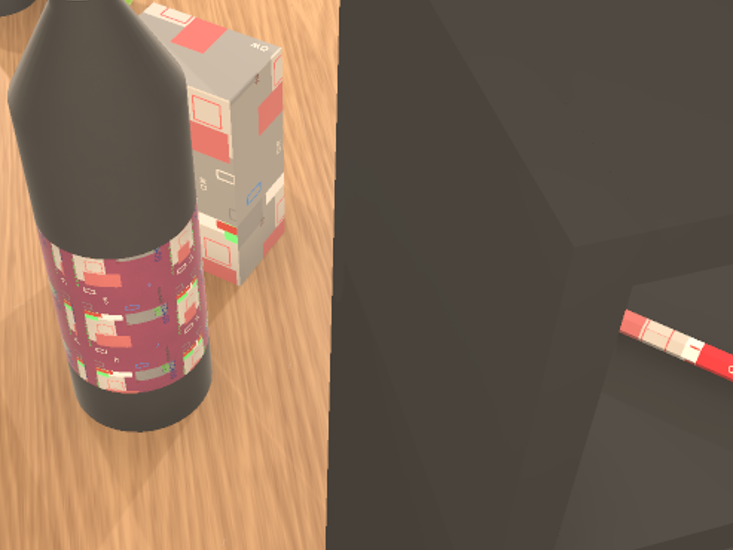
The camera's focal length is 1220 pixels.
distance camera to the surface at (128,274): 25.4 in
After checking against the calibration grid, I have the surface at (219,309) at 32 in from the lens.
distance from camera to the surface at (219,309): 32 in
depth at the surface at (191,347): 28.1 in
